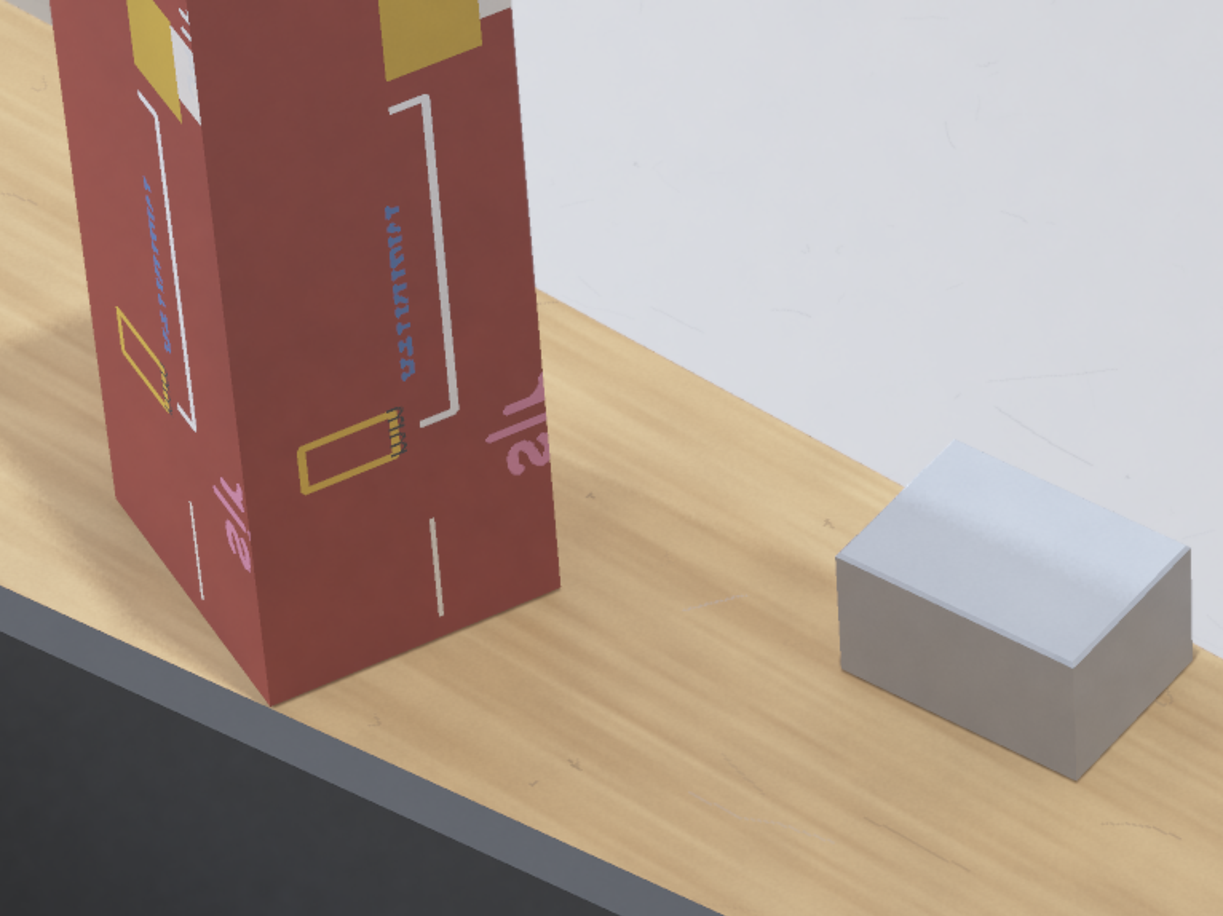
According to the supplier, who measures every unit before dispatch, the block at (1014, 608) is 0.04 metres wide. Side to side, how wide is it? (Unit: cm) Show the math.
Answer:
Real span = 4.0 cm (as stated)
There's nothing to calculate: the width is 4.0 cm.
